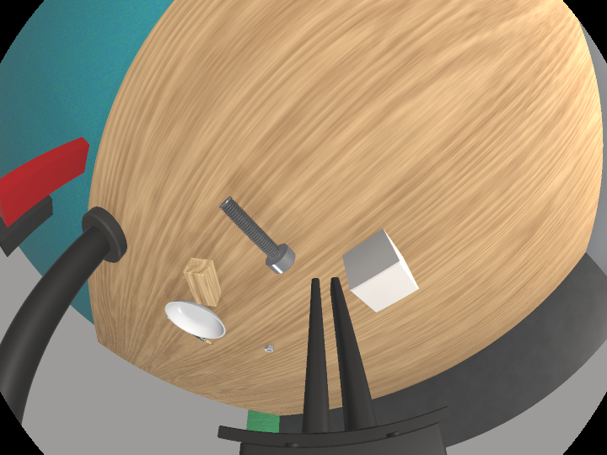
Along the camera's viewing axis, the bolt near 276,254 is 8.5 in out.
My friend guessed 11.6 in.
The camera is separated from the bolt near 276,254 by 8.5 in.
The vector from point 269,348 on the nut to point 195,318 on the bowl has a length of 5.8 in.
